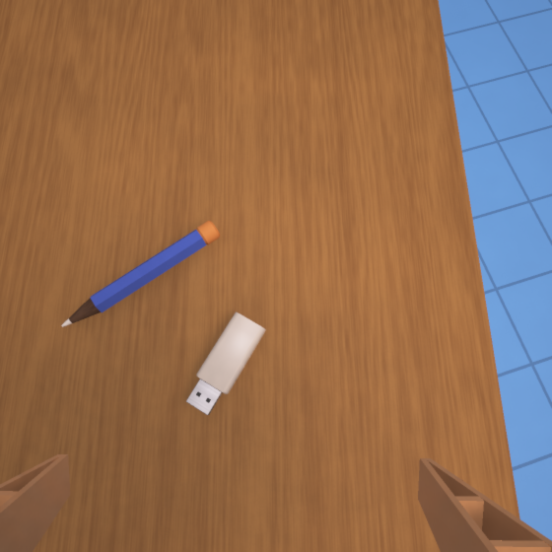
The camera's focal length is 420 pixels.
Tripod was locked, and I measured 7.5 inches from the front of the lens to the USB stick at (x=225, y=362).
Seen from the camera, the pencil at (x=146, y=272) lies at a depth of 7.9 inches.
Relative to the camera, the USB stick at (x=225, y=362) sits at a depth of 7.5 inches.
